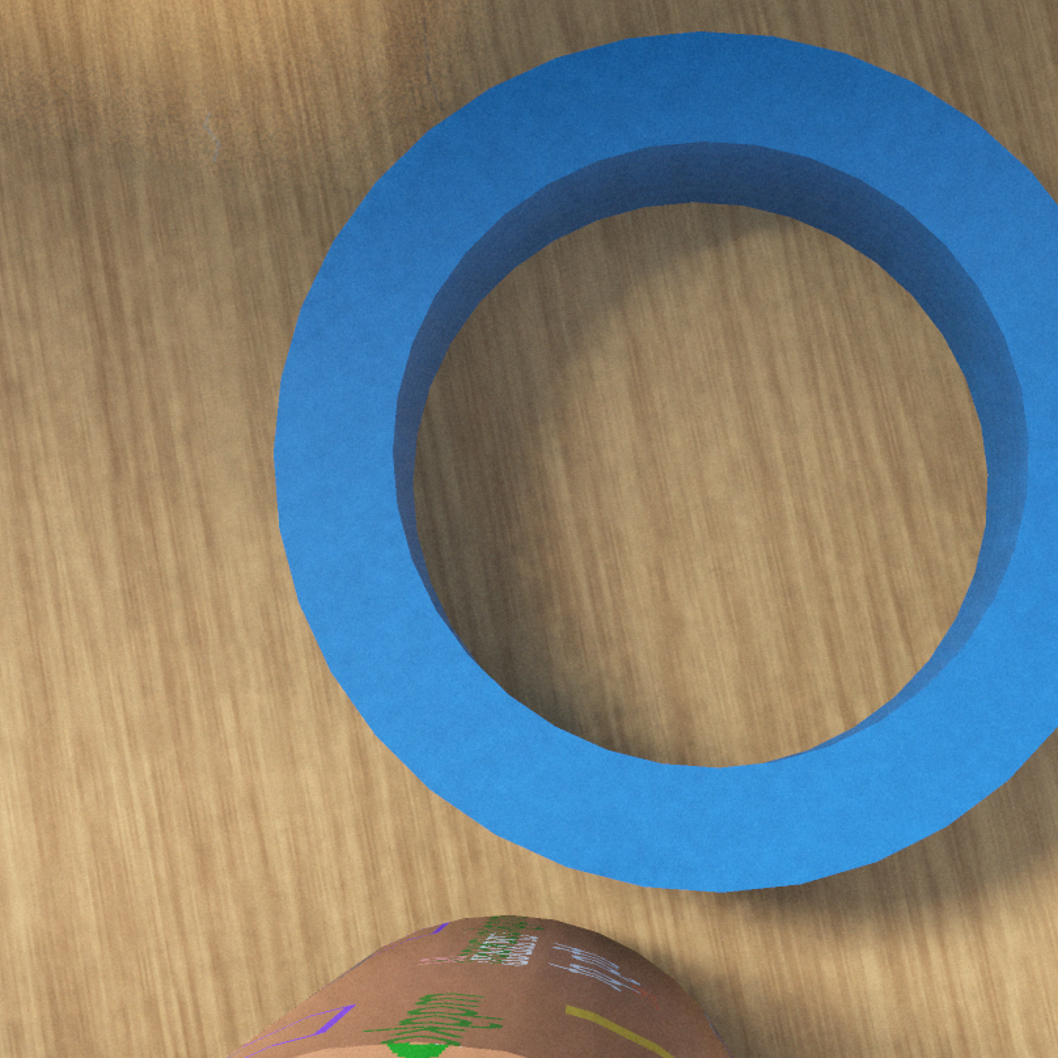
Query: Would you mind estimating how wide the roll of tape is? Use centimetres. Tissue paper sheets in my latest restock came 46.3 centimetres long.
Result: about 10.4 centimetres
